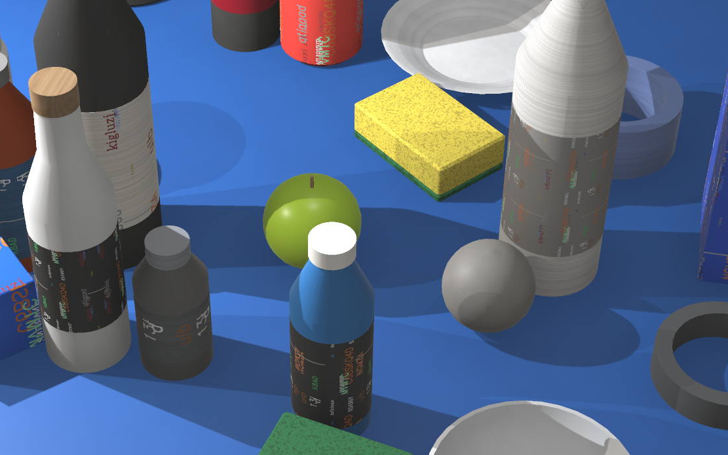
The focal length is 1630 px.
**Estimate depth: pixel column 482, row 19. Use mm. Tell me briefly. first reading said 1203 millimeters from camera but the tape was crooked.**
I'd say 1454 millimeters.

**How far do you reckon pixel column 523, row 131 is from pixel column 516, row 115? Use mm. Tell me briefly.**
About 12 millimeters apart.

